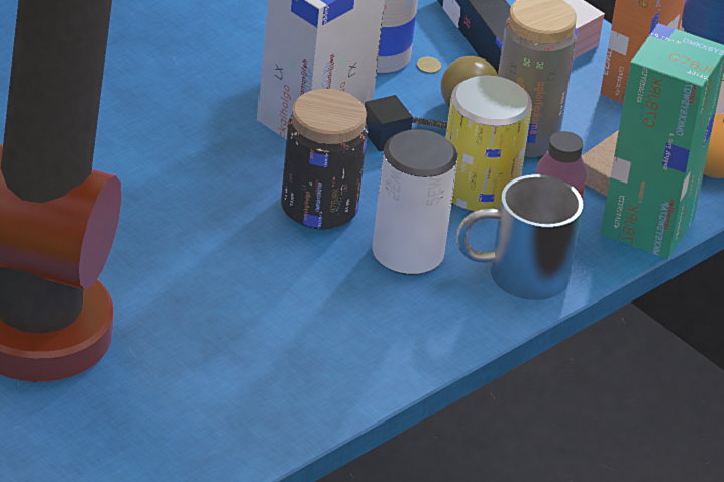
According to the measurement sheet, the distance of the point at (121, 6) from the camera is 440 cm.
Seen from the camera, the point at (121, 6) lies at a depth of 440 cm.
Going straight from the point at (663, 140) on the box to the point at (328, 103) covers 42 cm.
